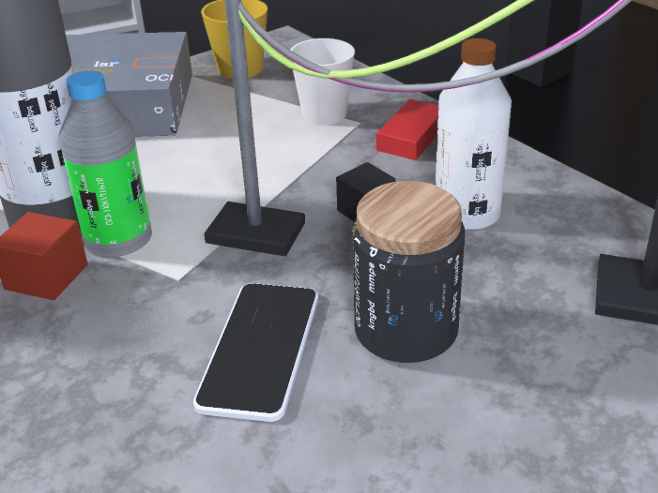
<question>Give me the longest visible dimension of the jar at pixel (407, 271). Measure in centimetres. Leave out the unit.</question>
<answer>14</answer>
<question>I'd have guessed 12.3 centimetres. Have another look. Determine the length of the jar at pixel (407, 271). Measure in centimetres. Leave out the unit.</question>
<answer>14</answer>
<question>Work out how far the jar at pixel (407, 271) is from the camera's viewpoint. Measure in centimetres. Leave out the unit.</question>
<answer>59.8</answer>
